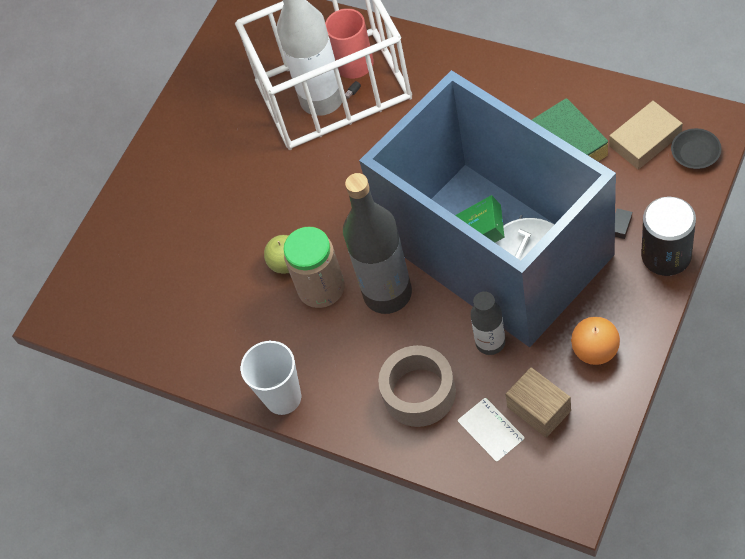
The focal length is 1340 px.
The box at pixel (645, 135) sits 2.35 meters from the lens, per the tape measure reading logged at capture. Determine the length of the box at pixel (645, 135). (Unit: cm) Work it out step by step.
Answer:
Distance = 235.0 cm (from the question)
Endpoints: (620, 155), (670, 114)
Size in the image = sqrt((670 - 620)^2 + (155 - 114)^2) = 65 px
Real size = distance * size in the image / focal length = 235.0 * 65 / 1340 = 11.4 cm
